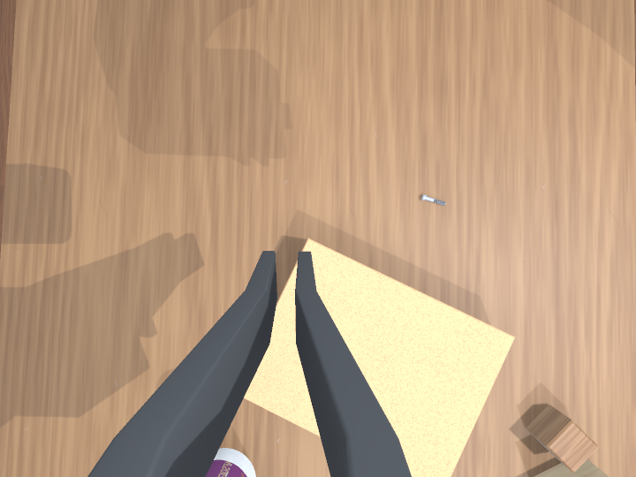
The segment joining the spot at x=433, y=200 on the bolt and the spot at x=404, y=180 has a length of 27 millimeters.
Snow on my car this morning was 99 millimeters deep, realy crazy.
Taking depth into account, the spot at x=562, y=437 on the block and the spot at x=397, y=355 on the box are 127 millimeters apart.
